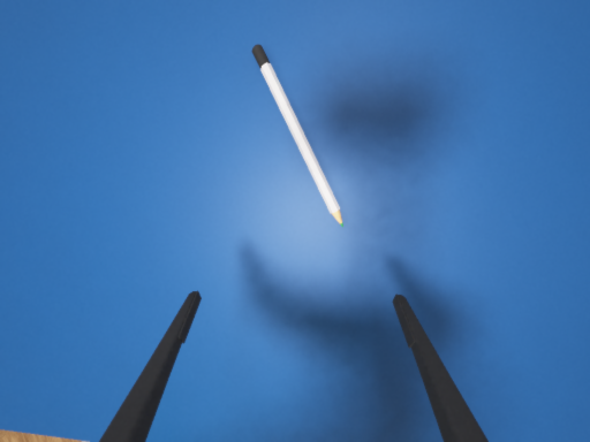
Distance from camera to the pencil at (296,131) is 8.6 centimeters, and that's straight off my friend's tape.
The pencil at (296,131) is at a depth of 8.6 centimeters.
